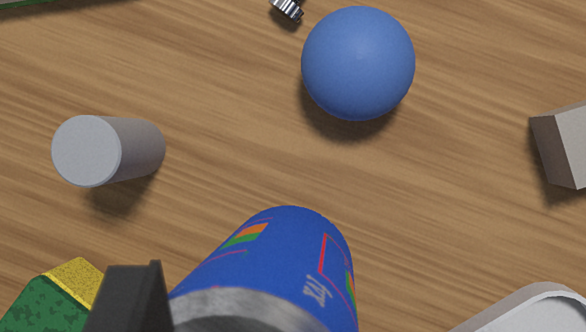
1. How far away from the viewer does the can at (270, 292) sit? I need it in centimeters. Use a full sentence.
The can at (270, 292) is at a depth of 11.1 cm.
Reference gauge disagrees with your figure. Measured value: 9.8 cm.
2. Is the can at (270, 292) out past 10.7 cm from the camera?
no
